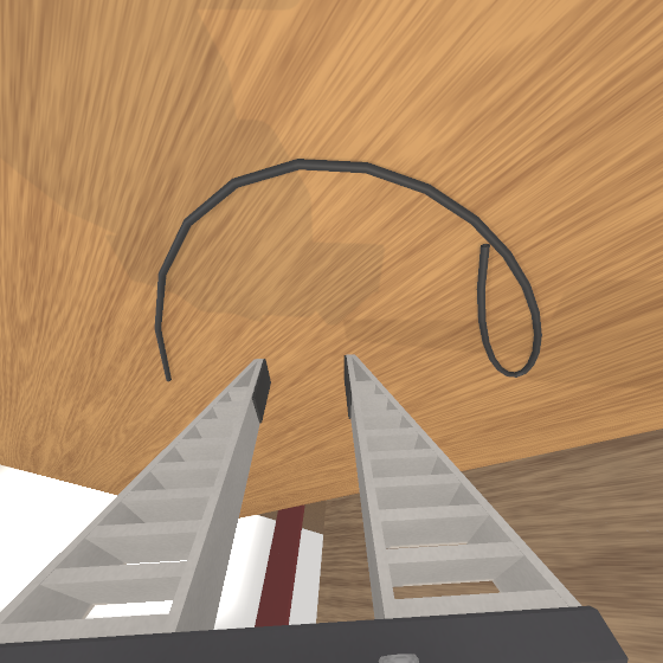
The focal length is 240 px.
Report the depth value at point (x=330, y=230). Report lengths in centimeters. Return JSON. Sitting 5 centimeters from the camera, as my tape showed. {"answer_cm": 5}
